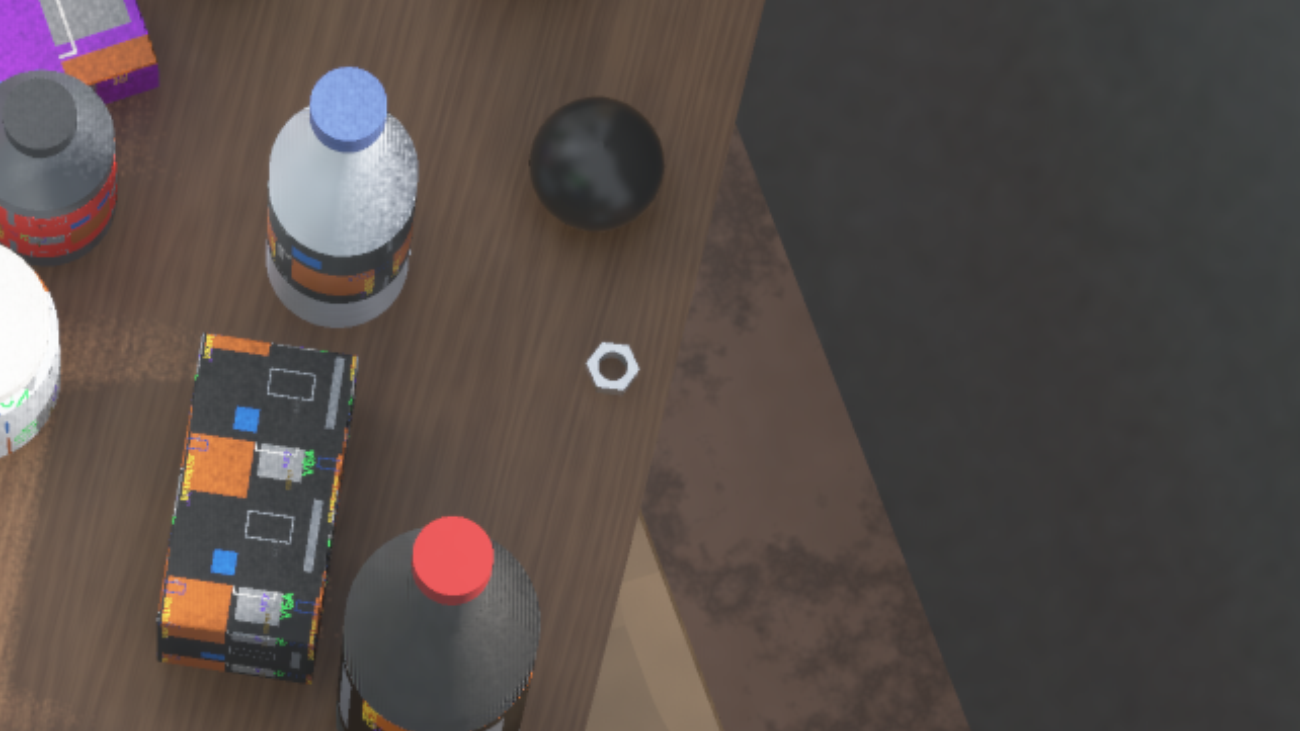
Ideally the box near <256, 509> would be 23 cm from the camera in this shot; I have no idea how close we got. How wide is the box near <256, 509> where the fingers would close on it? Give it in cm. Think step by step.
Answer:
Depth ≈ 285.4 cm
Edges: (177, 496), (335, 520)
Size in the image = √((335 − 177)² + (520 − 496)²) = 160 px
Focal length ≈ 7050 px
Physical size = depth × size in the image / focal length = 285.4 × 160 / 7050 = 6.5 cm
